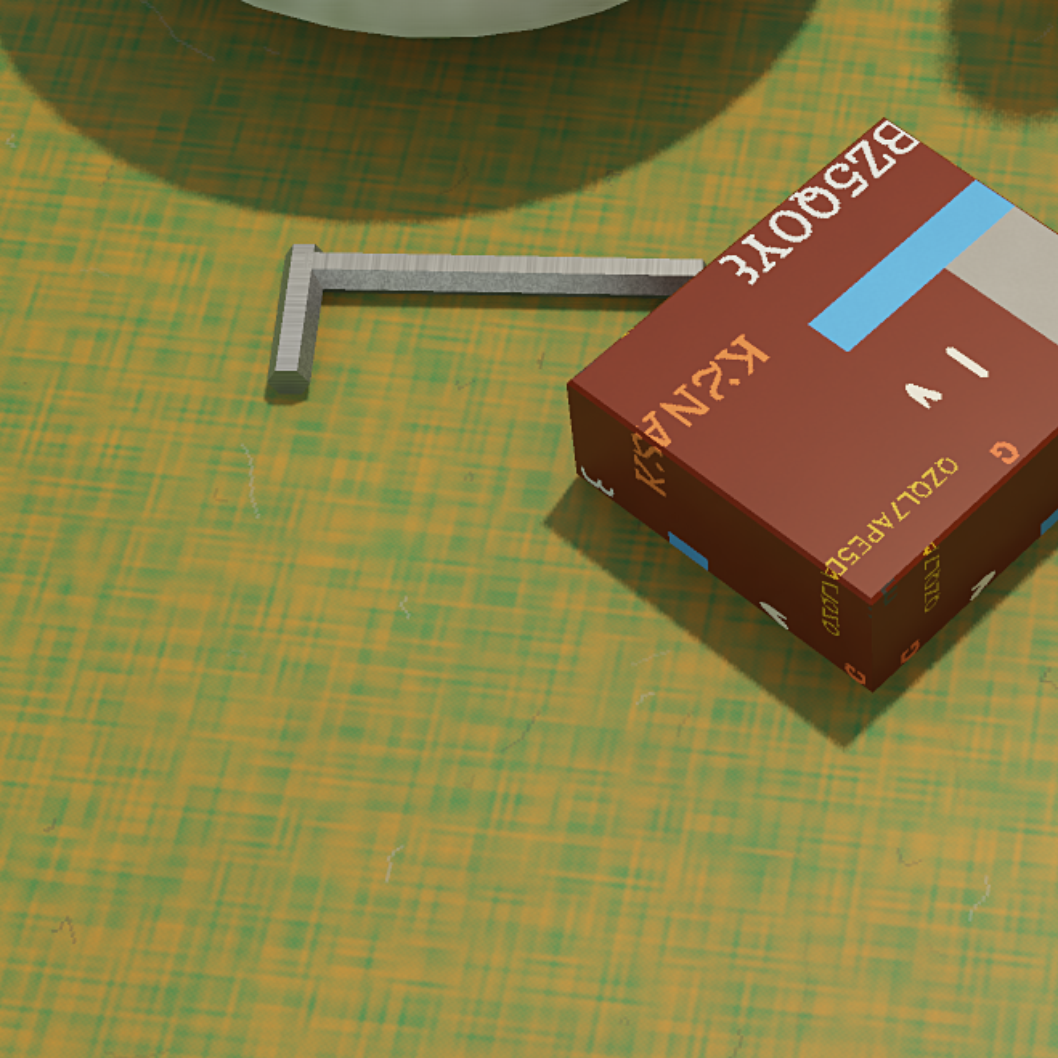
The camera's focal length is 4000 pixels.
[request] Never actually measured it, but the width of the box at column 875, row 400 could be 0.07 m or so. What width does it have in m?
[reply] 0.091
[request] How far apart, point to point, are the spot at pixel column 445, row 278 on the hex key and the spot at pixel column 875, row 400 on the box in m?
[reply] 0.099
